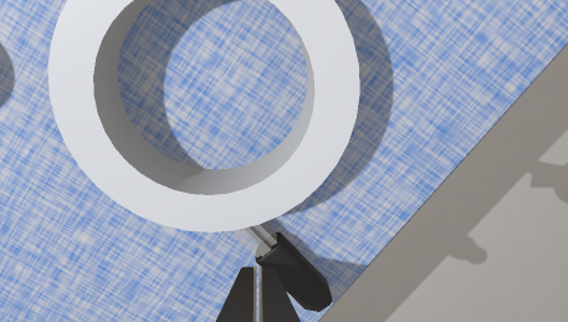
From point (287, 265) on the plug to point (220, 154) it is 5.4 centimetres.
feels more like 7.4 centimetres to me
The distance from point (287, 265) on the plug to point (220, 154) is 5.4 centimetres.
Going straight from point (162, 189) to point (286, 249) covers 5.9 centimetres.
